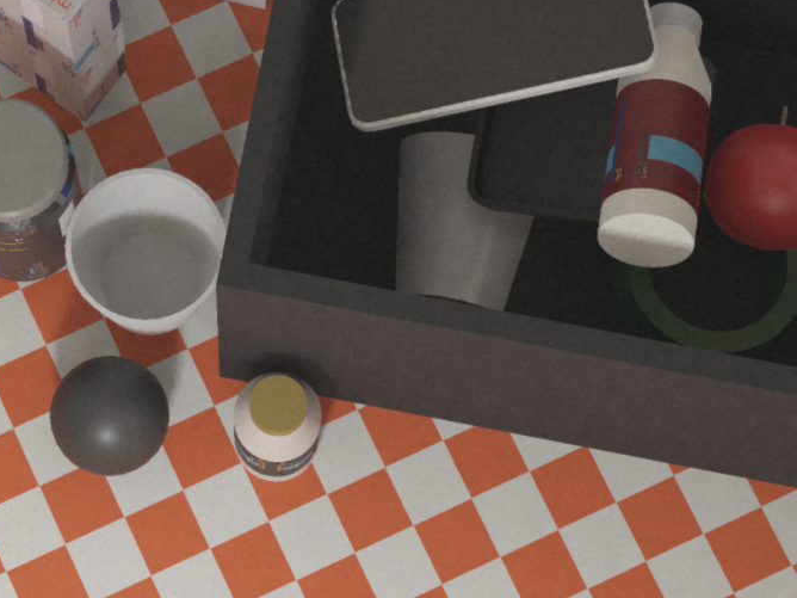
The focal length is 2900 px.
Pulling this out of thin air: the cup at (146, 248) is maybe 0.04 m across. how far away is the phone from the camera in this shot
1.48 m.
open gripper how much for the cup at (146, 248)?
0.09 m.
